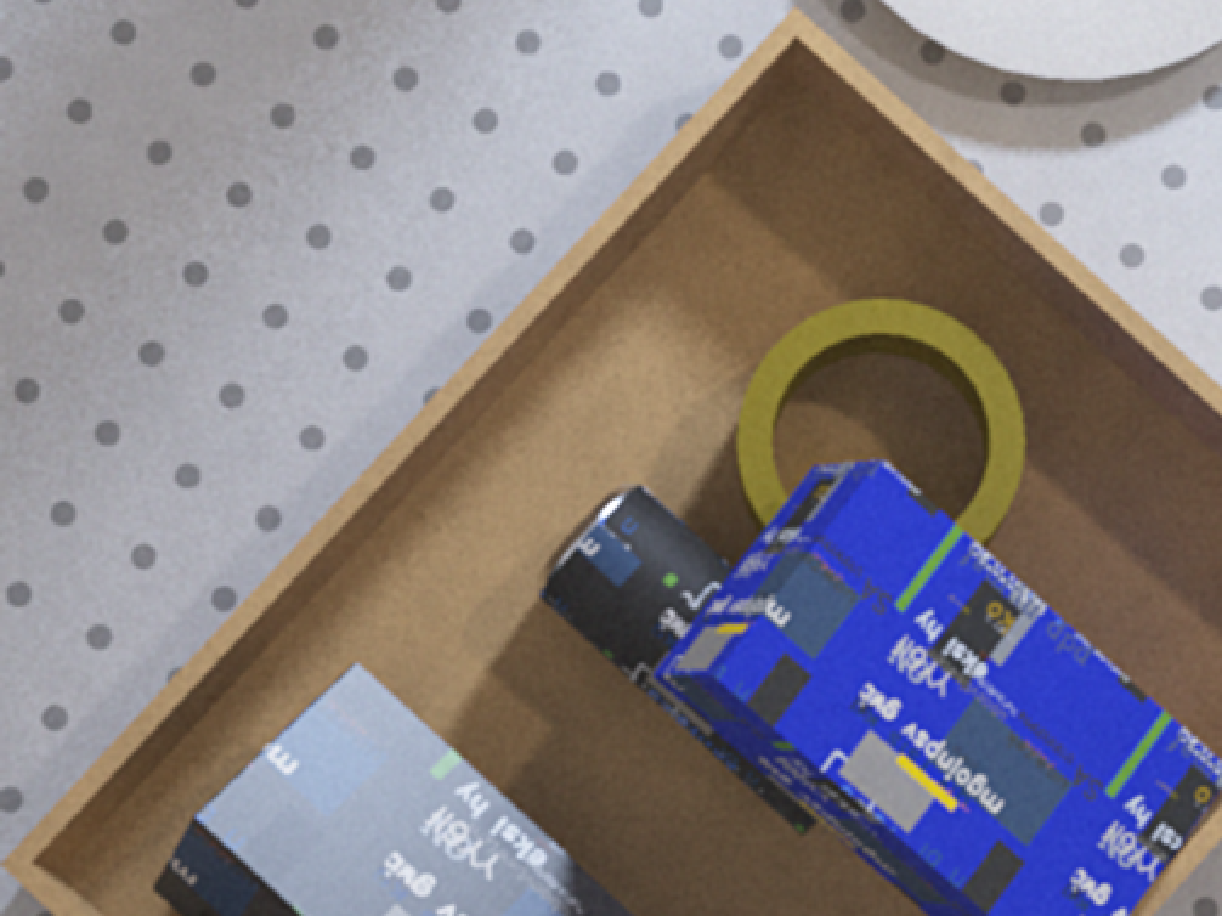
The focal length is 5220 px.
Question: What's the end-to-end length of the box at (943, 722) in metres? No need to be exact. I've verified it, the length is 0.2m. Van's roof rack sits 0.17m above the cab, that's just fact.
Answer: 0.2m.

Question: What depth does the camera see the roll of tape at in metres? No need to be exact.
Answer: 2.1m.

